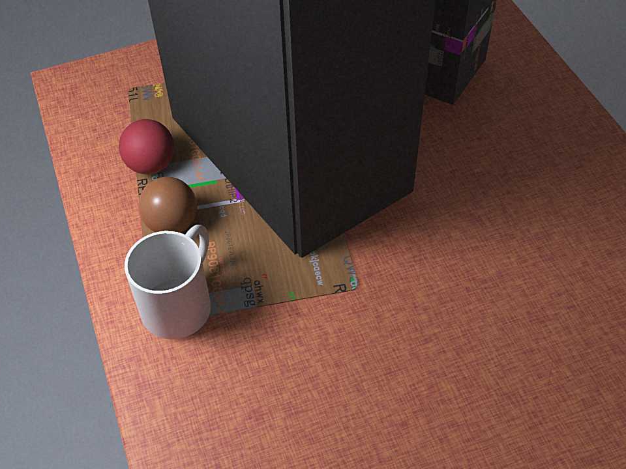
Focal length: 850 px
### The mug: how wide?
Around 7.3cm across.

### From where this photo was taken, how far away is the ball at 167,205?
Looks like 93.1cm.

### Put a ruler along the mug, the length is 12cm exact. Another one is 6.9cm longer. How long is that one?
That would be 18.9cm.

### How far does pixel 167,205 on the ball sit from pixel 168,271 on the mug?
7.7cm

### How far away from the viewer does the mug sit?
Depth: 97.9cm.

